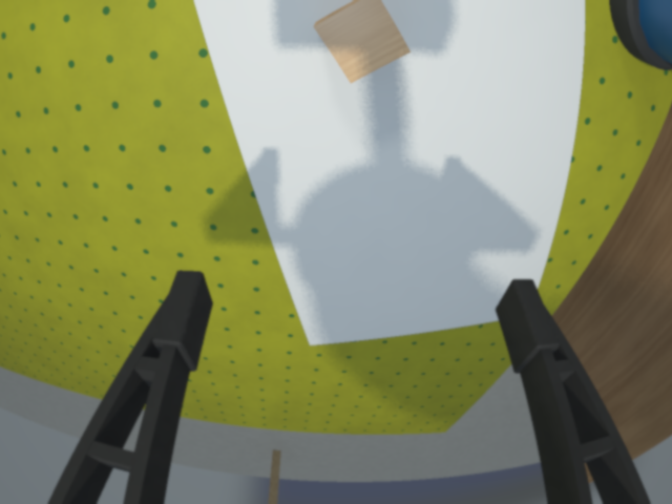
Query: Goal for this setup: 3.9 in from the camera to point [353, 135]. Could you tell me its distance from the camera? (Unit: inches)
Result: 8.7 in from the camera.
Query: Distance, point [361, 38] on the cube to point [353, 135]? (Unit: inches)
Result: Around 3 in.
